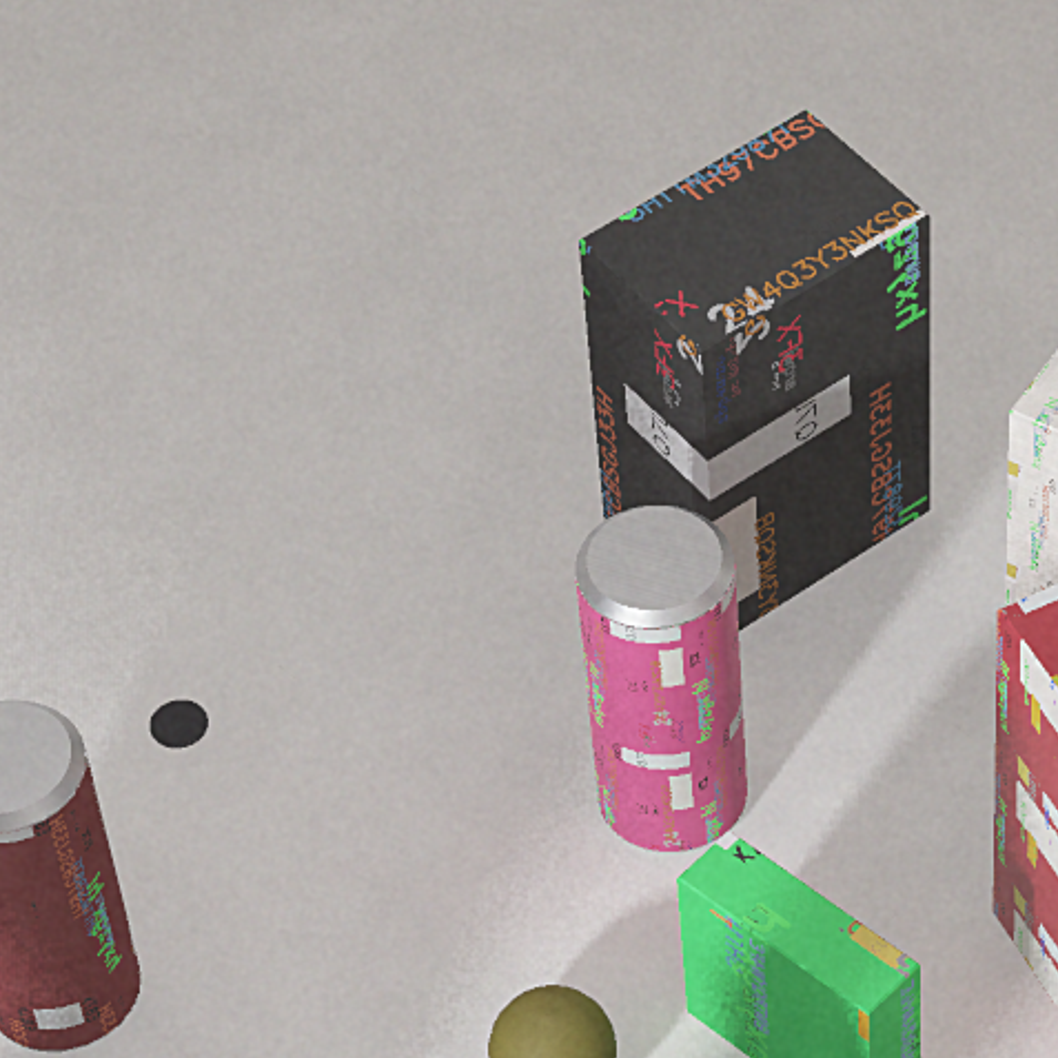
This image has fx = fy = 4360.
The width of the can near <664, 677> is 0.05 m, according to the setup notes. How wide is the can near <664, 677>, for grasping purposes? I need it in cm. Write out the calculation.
Actual span = 5.0 cm (as stated)
So the width is 5.0 cm.
